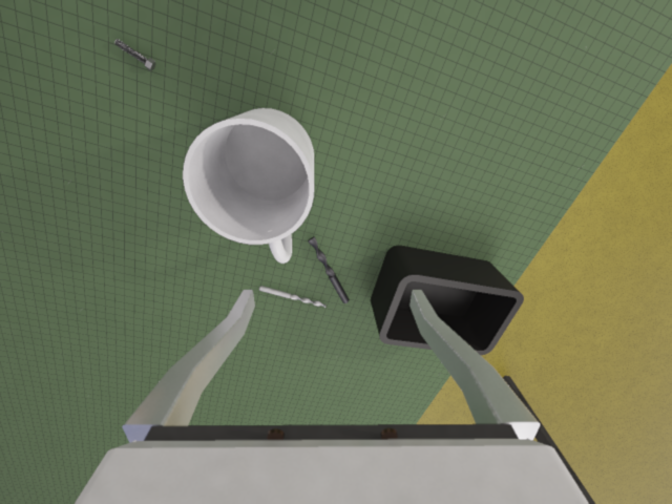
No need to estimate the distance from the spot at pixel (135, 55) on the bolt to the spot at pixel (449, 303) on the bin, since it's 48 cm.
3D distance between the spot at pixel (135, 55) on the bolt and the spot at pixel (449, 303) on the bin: 48 cm.
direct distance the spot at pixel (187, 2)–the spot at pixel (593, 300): 237 cm.
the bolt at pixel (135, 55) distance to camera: 28 cm.
